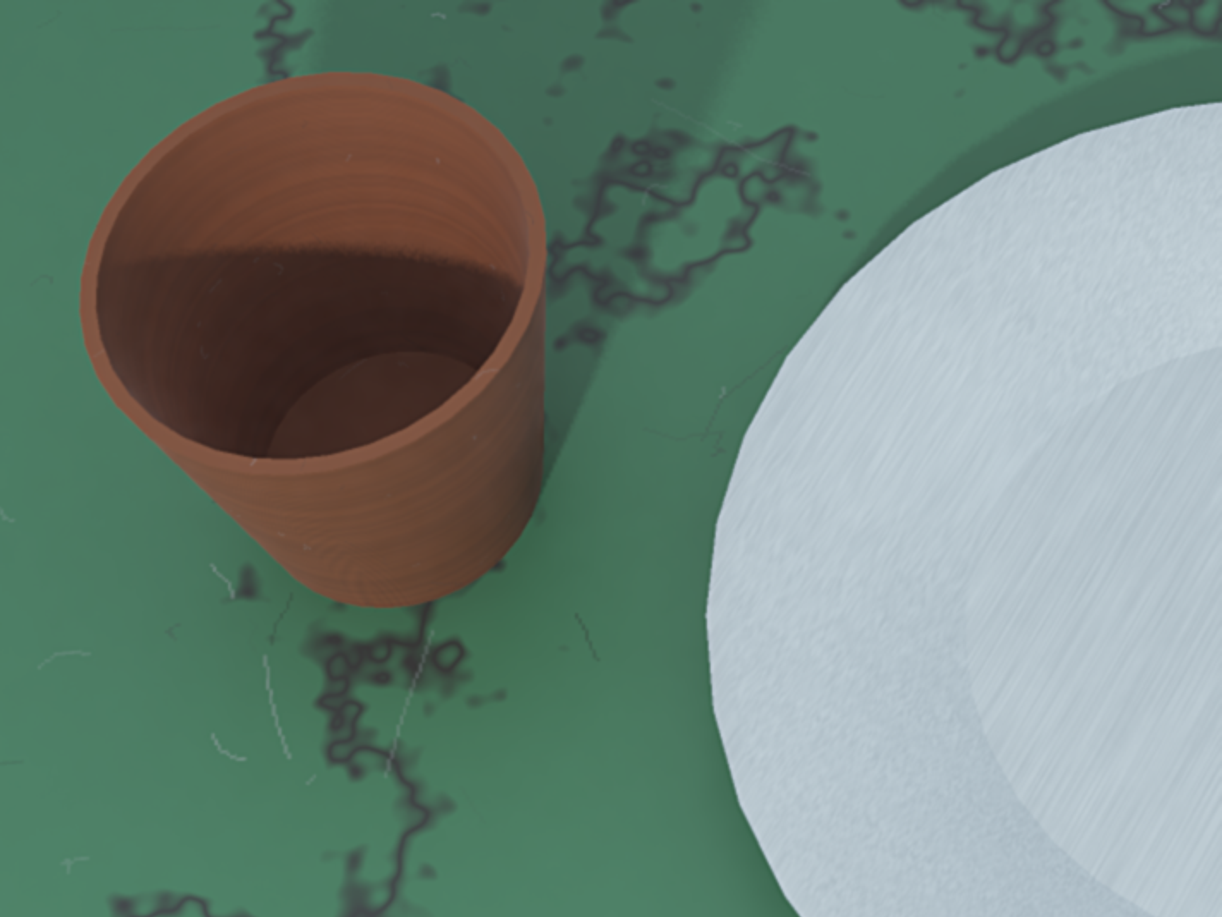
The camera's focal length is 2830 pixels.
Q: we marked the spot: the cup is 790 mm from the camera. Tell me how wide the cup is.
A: around 113 mm
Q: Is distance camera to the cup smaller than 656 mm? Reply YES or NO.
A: NO
